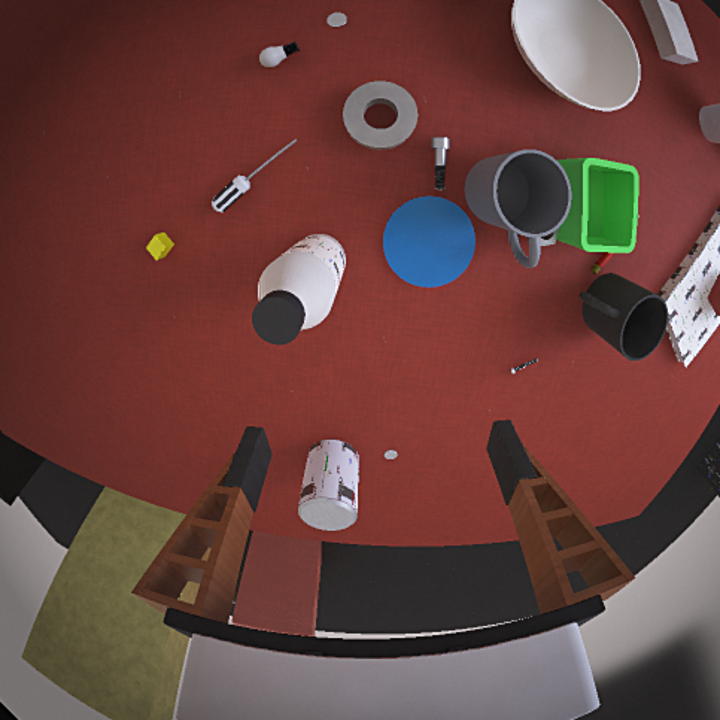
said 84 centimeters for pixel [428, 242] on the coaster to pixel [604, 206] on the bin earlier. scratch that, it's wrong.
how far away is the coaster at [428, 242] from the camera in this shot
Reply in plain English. It's about 30.9 centimeters away.
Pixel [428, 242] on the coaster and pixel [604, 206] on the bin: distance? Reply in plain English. My estimate is 22.3 centimeters.
